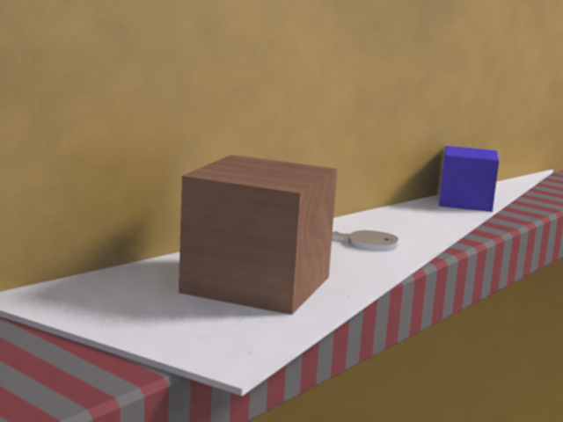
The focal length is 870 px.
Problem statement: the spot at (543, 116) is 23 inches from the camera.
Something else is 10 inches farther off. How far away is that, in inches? 33 inches
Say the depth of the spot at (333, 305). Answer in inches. 13.2 inches
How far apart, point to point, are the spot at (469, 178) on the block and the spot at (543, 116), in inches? 5.2 inches
